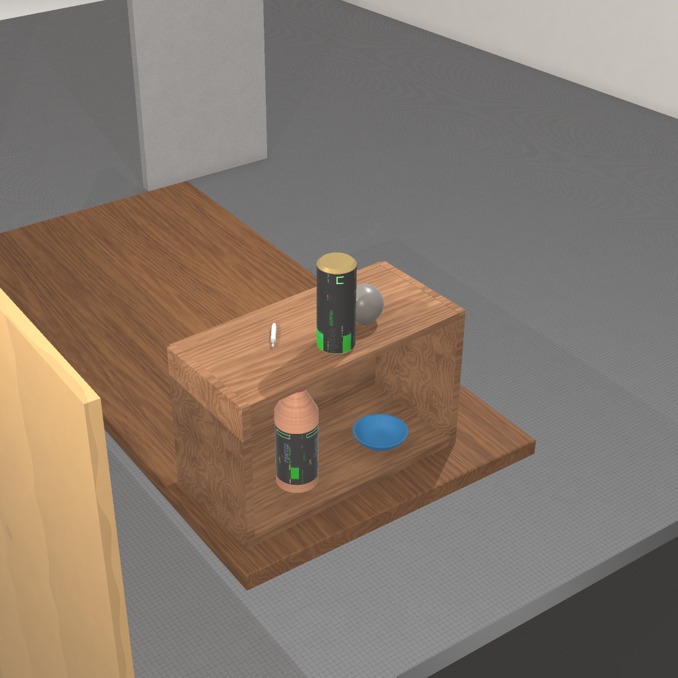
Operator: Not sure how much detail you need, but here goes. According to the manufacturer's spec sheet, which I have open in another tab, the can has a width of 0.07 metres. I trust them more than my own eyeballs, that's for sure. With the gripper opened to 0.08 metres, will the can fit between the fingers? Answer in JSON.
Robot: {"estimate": true}
